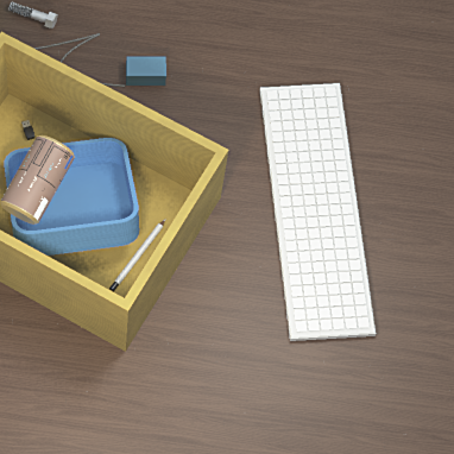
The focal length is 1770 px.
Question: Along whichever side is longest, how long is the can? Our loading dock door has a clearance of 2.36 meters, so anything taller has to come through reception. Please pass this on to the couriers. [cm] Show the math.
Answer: Distance from the camera ≈ 263.7 cm
Edges: (16, 217), (59, 141)
Size in pixels = √((59 − 16)² + (217 − 141)²) = 87 px
True size = distance from the camera × size in pixels ÷ focal length = 263.7 × 87 ÷ 1770 = 13.0 cm
